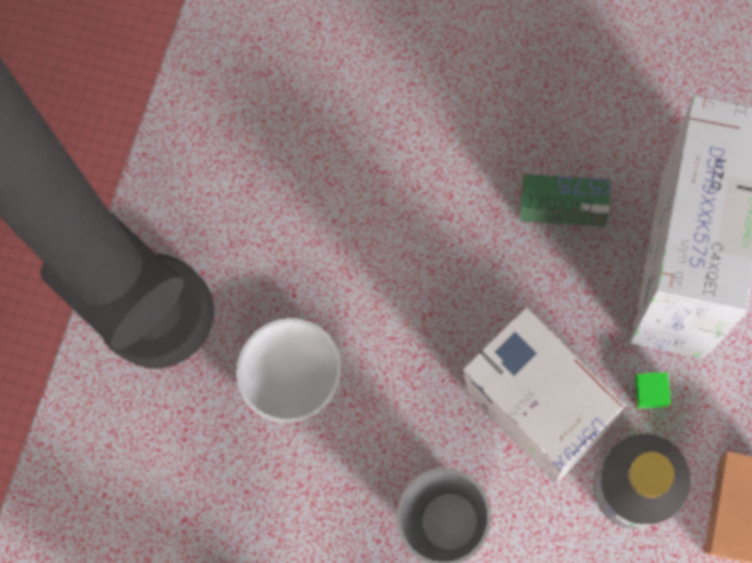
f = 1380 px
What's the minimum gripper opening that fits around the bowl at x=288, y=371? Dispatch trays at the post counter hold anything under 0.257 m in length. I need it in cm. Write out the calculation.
Distance from the camera ≈ 110.9 cm
Endpoints: (237, 371), (339, 371)
Size in the image = 339 − 237 = 102 px
Actual size = distance from the camera × size in the image / focal length = 110.9 × 102 / 1380 = 8.2 cm
